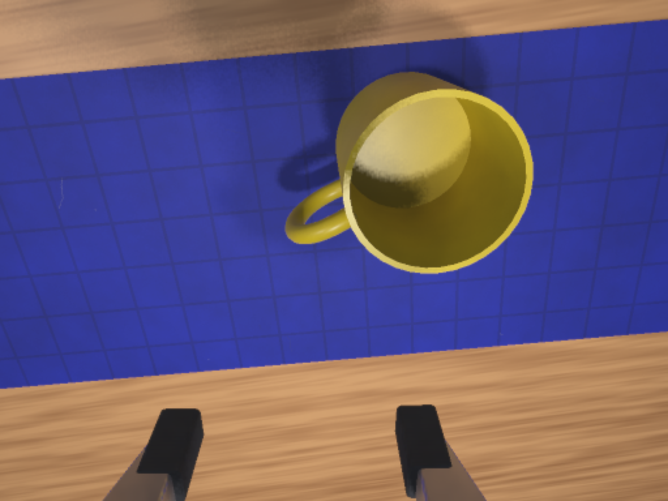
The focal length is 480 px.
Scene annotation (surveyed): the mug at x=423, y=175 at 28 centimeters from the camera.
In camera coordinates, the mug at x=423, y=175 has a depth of 28 centimeters.
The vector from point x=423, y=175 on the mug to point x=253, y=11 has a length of 12.6 centimeters.
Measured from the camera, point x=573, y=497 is 40.6 centimeters away.
